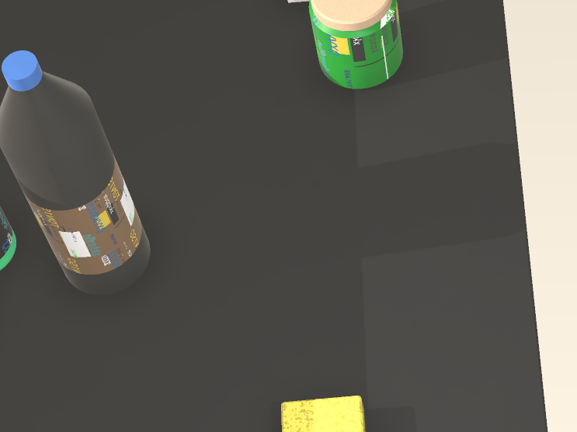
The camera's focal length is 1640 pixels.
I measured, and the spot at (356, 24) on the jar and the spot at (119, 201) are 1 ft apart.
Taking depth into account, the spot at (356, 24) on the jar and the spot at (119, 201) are 1 ft apart.
